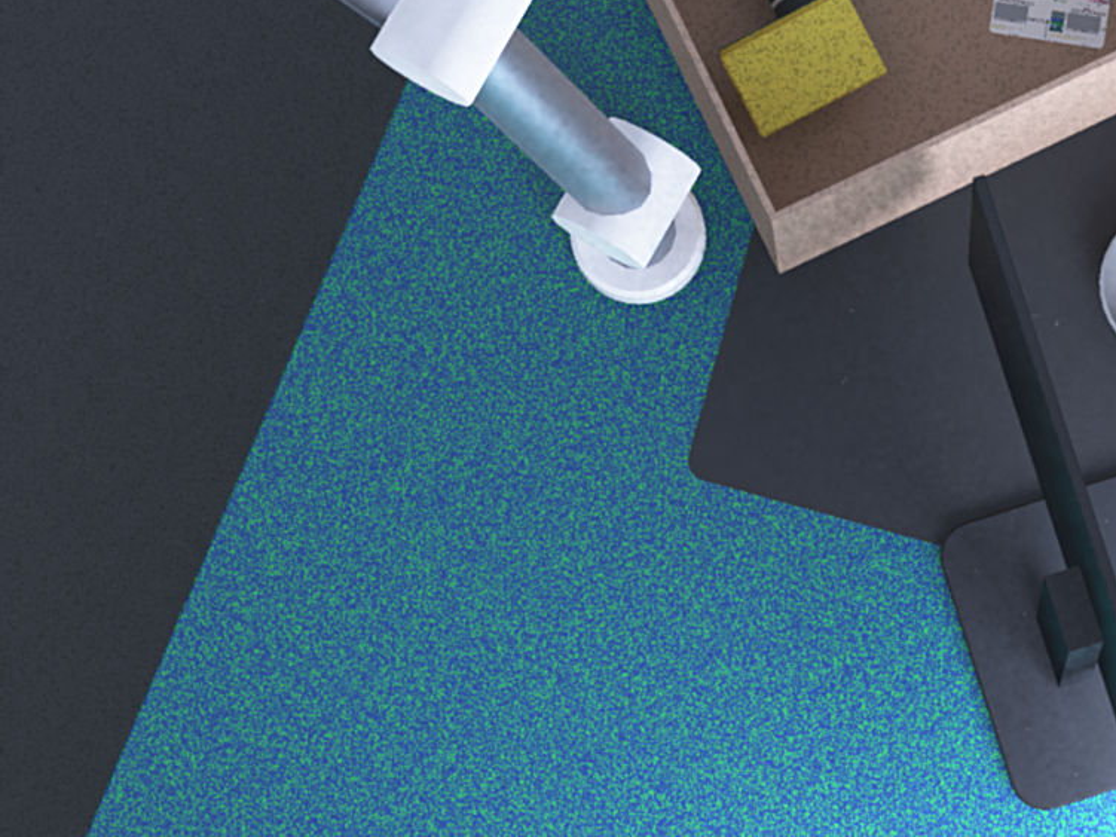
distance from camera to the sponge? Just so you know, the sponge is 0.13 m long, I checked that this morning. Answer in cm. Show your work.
Actual size = 13.0 cm (as stated)
Edges: (739, 94), (864, 29)
Size in pixels = √((864 - 739)² + (94 - 29)²) = 141 px
Focal length ≈ 5550 px
Distance = focal length · actual size / size in pixels = 5550 · 13.0 / 141 = 511.7 cm
